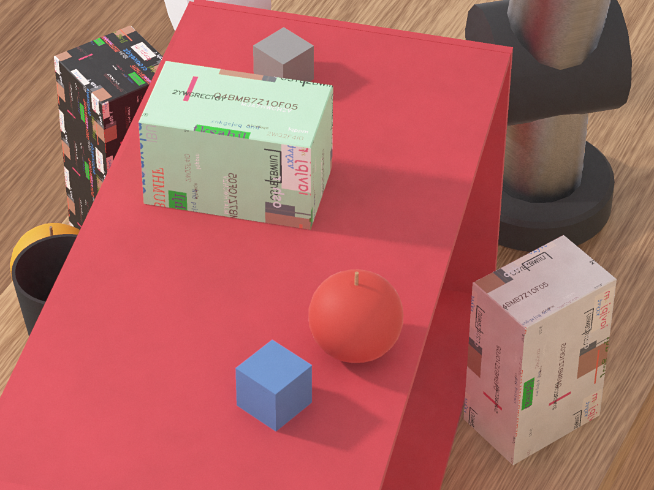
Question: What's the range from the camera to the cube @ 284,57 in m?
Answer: 1.72

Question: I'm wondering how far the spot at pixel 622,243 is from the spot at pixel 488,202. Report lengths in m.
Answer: 0.18

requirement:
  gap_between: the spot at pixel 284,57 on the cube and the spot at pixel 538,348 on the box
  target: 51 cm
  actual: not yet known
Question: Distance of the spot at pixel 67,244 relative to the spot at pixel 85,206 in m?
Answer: 0.1

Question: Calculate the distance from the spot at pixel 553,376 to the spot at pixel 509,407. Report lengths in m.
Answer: 0.04

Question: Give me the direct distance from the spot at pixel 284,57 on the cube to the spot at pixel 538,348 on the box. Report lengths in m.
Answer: 0.29

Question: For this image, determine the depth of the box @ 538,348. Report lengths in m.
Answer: 1.75

